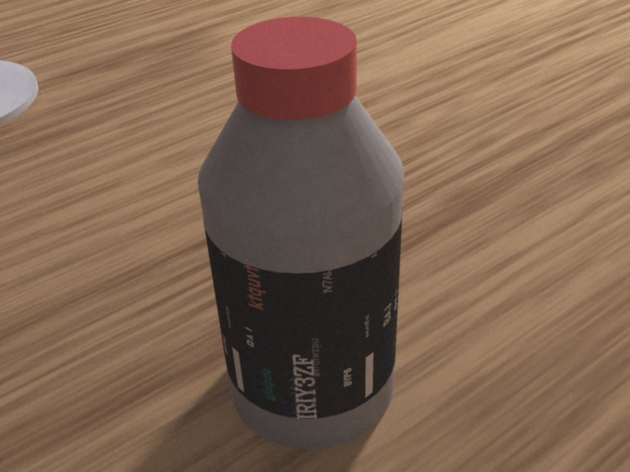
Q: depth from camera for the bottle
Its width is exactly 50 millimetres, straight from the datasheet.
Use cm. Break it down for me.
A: True size ≈ 5.0 cm (as stated)
Opposite edges: (205, 229), (401, 236)
Apparent size = √((401 - 205)² + (236 - 229)²) = 196 px
Focal length ≈ 750 px
Distance from the camera = focal length × true size / apparent size = 750 × 5.0 / 196 = 19.1 cm
